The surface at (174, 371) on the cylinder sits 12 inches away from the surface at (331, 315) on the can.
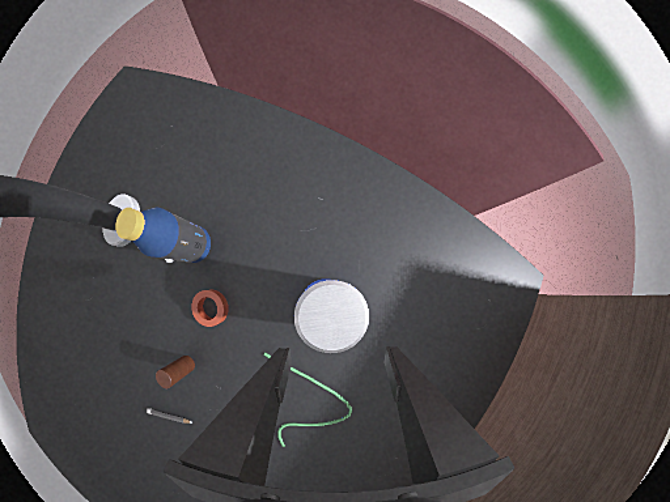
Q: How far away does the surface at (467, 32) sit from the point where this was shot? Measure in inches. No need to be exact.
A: 13 inches.
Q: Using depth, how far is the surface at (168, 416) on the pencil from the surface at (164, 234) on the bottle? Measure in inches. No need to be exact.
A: 16 inches.
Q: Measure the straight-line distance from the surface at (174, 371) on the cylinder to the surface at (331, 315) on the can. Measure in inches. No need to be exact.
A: 12 inches.
